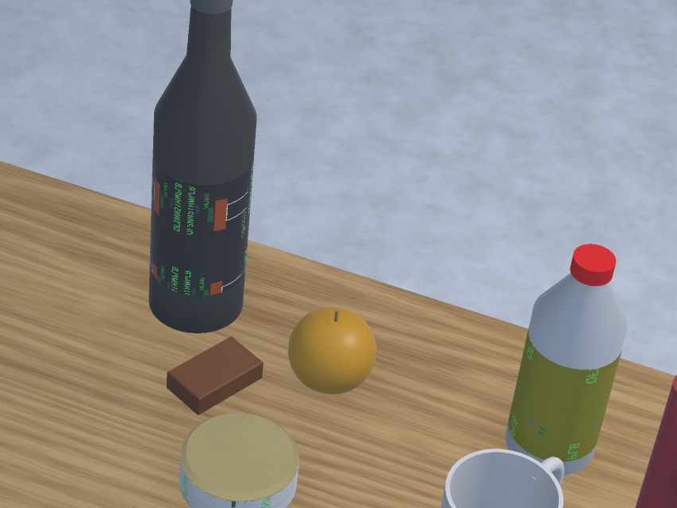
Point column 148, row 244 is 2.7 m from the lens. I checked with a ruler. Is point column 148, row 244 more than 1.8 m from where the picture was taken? Yes.
